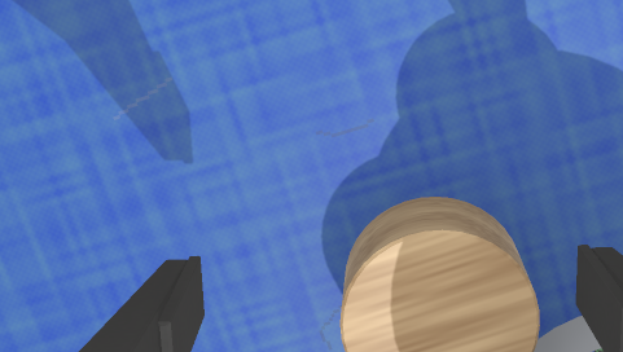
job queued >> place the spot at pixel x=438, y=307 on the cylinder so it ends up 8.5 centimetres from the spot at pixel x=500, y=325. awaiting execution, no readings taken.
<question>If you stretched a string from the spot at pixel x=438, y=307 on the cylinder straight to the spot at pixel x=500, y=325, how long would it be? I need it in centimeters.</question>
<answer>Around 1.2 centimetres, point to point.</answer>
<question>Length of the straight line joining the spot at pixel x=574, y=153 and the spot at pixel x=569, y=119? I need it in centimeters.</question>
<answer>Looks like 0.7 centimetres.</answer>
